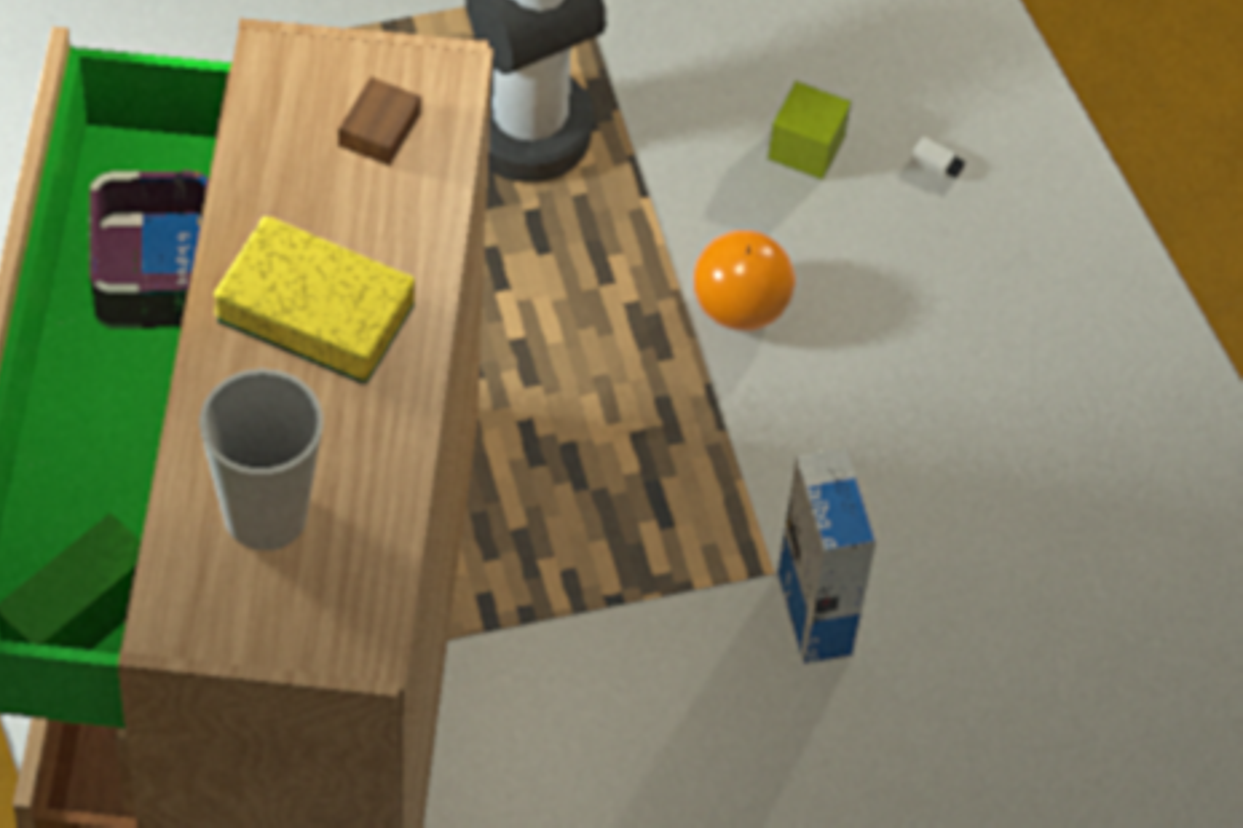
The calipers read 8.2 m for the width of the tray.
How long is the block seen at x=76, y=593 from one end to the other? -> 0.1 m.
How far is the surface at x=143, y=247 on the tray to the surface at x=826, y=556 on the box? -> 0.55 m.
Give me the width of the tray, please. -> 8.2 m can't be right. It looks like about 0.07 m.
